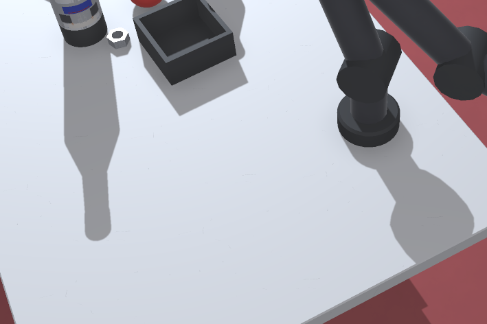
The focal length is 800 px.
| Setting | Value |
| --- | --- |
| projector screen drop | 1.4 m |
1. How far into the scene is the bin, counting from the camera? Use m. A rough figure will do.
1.4
